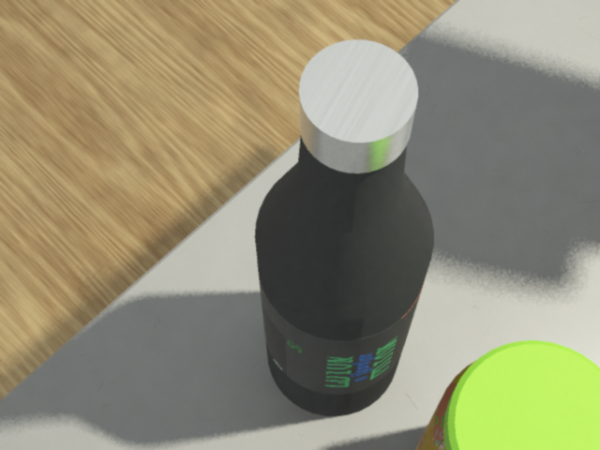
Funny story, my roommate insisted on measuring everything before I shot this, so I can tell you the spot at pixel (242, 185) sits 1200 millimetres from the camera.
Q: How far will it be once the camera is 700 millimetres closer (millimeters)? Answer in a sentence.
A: That comes to 500 millimetres.
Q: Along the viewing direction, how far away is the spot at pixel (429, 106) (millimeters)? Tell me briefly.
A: 531 millimetres from the camera.
